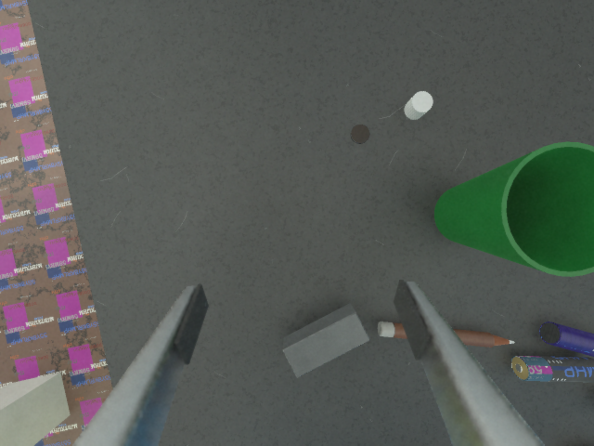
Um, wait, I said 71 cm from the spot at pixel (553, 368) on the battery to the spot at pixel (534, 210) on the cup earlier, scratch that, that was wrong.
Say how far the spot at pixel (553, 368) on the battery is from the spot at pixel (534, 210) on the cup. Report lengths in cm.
15.2 cm.

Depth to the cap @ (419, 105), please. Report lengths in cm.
24.2 cm.

